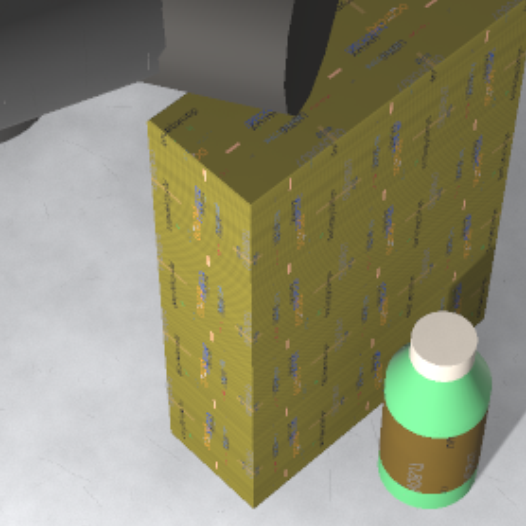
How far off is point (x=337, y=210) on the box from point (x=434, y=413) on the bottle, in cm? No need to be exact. 13 centimeters
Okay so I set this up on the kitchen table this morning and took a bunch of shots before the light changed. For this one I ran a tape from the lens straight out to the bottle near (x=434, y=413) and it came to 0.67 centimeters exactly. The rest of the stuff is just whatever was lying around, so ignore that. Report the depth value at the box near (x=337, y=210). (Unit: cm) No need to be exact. 84 centimeters
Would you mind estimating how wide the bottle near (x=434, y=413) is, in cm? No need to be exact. 5 centimeters
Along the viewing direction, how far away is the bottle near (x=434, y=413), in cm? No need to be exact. It looks closer to 91 centimeters, so I'd double-check that 0.67 centimeters.
